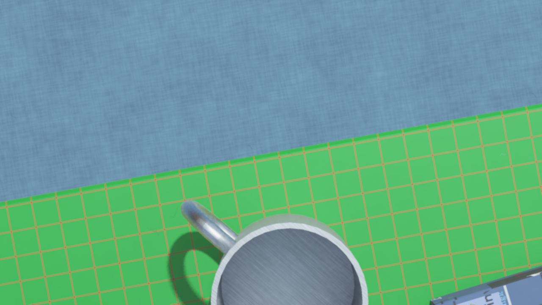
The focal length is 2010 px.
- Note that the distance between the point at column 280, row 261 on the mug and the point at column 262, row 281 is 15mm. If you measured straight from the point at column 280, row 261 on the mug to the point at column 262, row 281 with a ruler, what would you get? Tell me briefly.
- Using the given value, 15mm.
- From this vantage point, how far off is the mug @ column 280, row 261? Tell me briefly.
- Depth: 1153mm.
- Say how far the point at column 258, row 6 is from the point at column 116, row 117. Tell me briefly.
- Straight line: 183mm.
